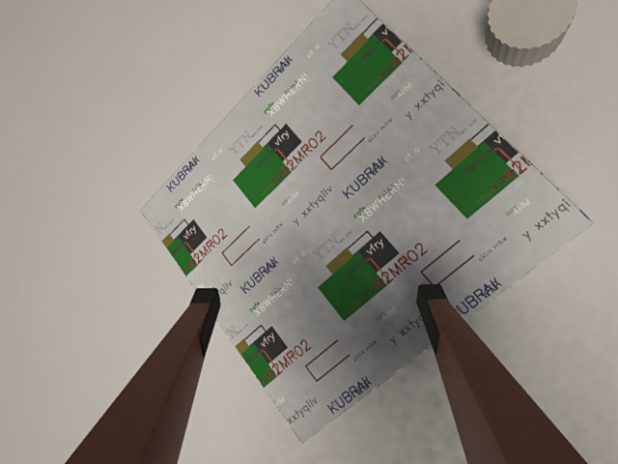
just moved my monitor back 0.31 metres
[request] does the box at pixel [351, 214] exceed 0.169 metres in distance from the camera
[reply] yep
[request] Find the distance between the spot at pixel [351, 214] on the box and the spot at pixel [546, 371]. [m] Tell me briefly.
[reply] About 0.127 metres.
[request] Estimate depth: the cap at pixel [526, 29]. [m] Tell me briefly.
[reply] Depth: 0.195 metres.
